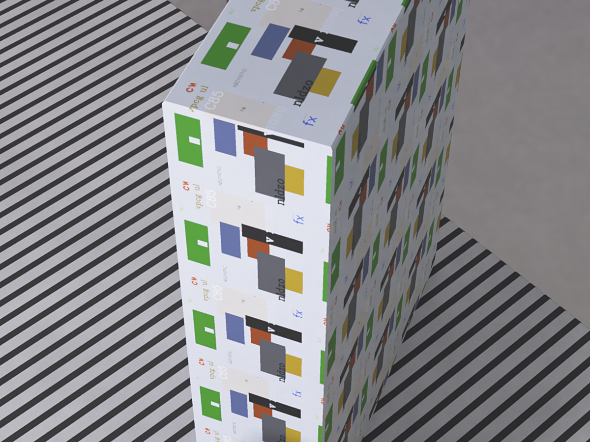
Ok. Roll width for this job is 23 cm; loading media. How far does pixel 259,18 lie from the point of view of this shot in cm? 45.7 cm.
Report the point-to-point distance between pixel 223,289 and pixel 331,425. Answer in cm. 10.1 cm.
